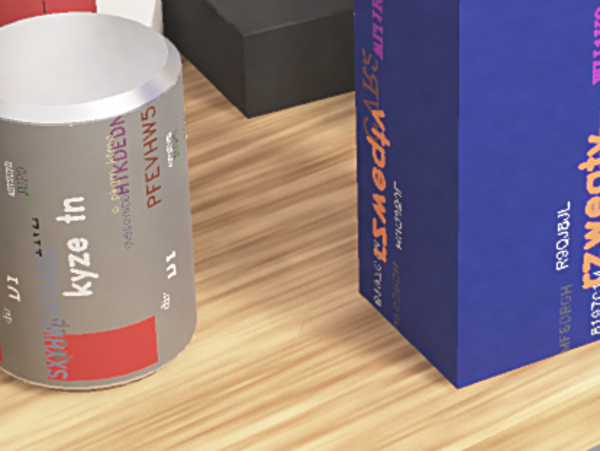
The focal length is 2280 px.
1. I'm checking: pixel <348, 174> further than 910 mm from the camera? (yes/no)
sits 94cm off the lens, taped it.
Yes.
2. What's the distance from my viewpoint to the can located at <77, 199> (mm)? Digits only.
770
